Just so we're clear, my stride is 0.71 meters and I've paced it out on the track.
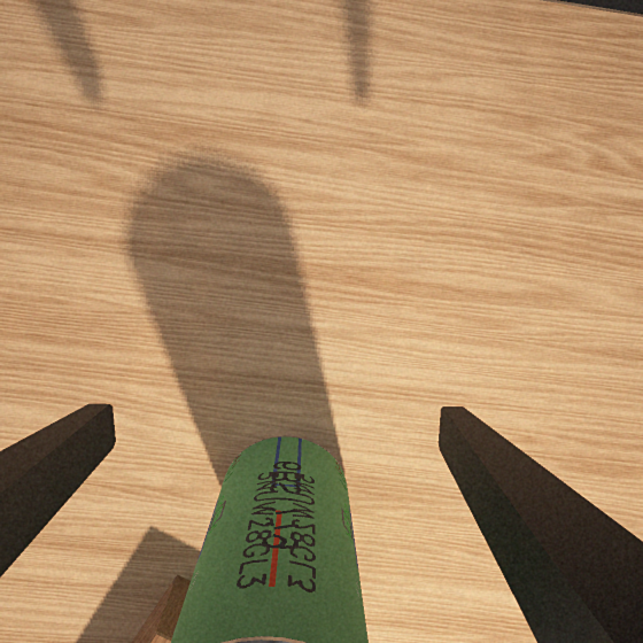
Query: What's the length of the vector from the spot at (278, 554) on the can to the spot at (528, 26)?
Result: 0.234 meters
